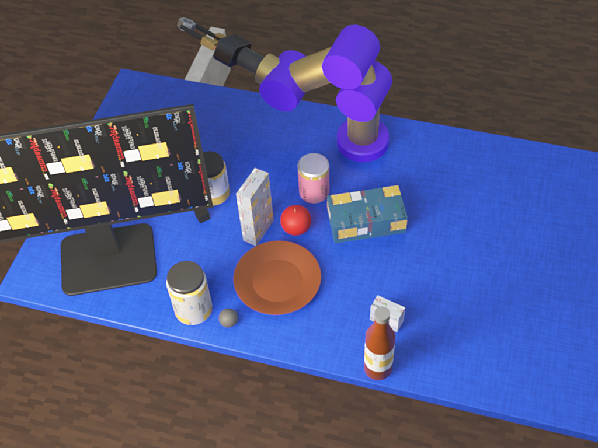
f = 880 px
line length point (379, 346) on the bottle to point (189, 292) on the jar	1.4 ft
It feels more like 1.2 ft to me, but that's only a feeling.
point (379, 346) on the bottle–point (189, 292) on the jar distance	1.4 ft
